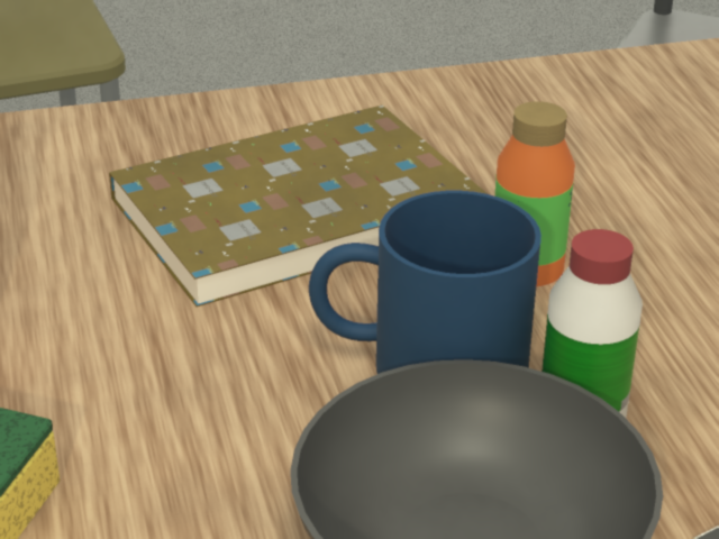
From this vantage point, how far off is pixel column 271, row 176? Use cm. 94.7
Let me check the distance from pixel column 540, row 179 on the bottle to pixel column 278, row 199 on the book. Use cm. 17.3
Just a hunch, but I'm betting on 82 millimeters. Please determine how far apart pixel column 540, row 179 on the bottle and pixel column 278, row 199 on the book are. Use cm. 17.3
